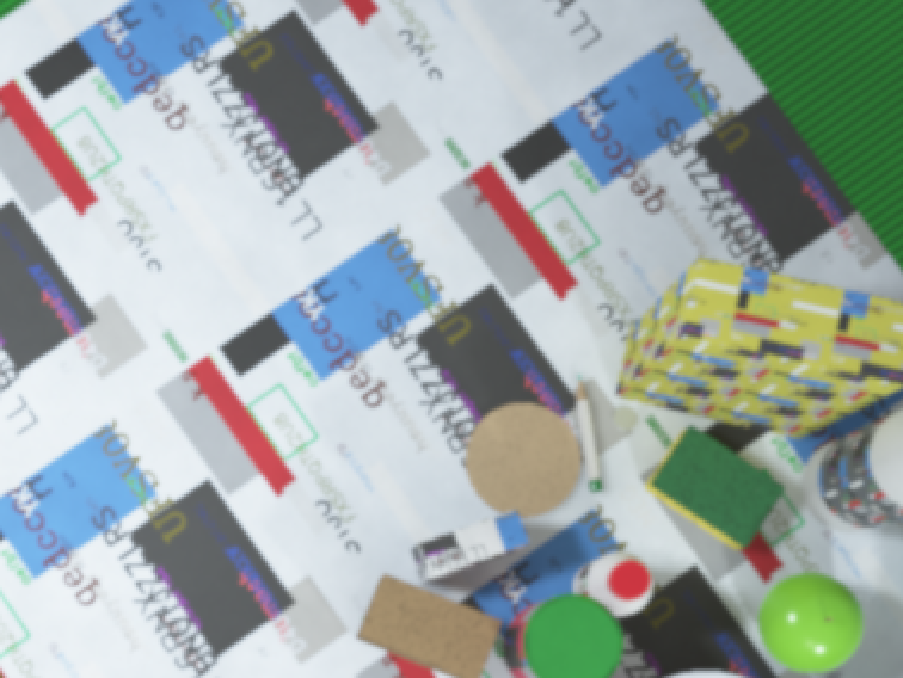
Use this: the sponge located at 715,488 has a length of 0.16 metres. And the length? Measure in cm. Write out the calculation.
Physical size ≈ 16.0 cm (given)
So the length is 16.0 cm.
